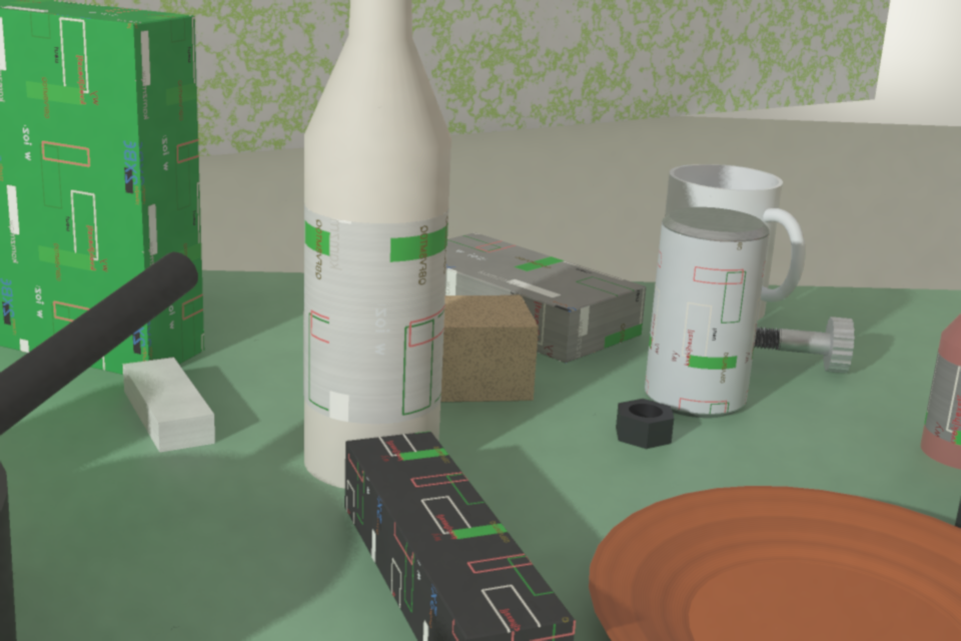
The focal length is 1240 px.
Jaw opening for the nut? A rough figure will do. The physical width of the nut comes out to 0.03 m.
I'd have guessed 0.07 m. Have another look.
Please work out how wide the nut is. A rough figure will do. The nut has a width of 0.03 m.
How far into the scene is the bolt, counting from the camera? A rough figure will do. Relative to the camera, the bolt sits at a depth of 0.86 m.
